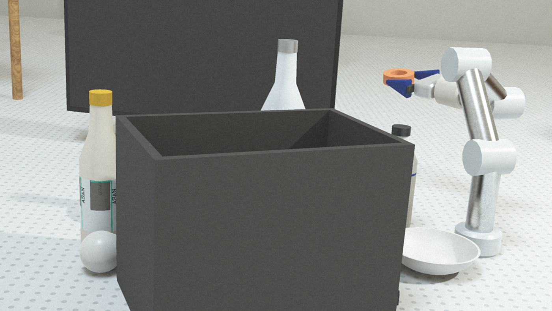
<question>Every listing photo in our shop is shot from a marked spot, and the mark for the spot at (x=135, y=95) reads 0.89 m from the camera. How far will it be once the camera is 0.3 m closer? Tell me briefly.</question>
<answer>That comes to 0.59 m.</answer>
